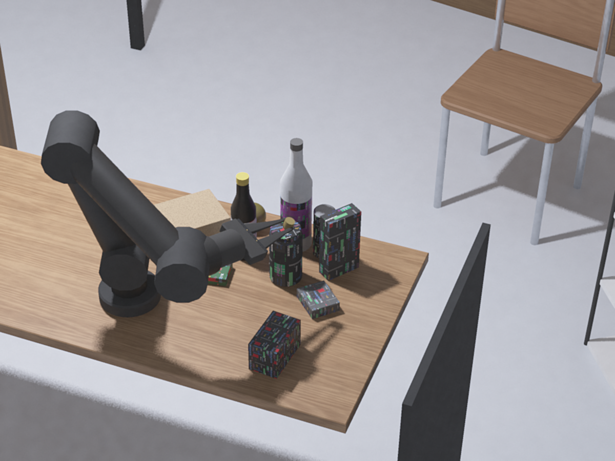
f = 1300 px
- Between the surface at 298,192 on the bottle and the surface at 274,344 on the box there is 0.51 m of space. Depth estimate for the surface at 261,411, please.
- 4.82 m
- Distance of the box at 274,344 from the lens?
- 3.44 m
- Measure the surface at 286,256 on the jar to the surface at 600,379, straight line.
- 1.82 m
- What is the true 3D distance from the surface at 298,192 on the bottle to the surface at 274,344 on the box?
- 0.51 m
